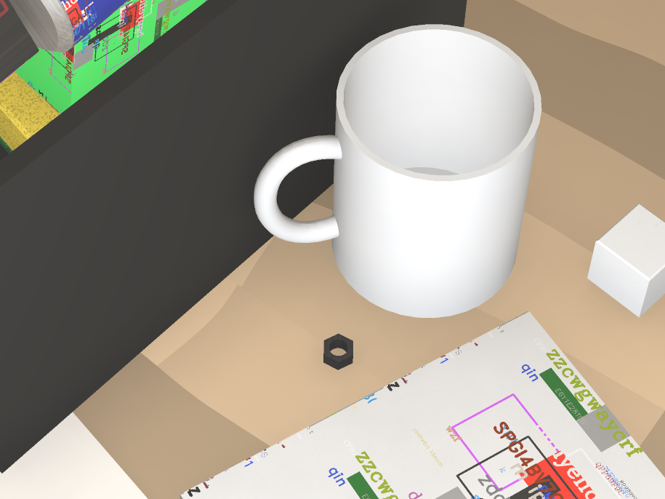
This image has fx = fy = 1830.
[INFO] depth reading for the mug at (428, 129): 0.84m
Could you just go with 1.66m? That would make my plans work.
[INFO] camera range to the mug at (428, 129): 0.84m
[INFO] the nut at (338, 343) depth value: 0.8m
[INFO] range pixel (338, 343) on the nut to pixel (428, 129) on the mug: 0.11m
